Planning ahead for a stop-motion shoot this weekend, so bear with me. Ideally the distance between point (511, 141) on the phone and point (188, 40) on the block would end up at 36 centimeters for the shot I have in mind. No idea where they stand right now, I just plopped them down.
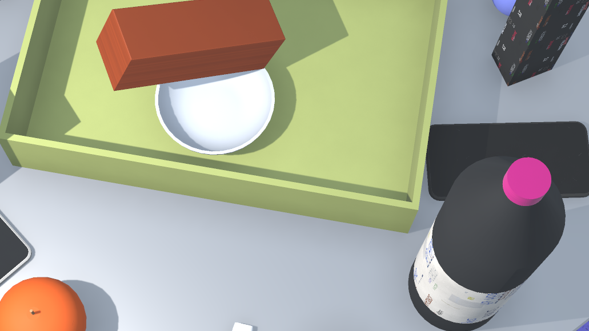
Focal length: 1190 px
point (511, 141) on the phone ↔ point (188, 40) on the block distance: 32.8 centimeters
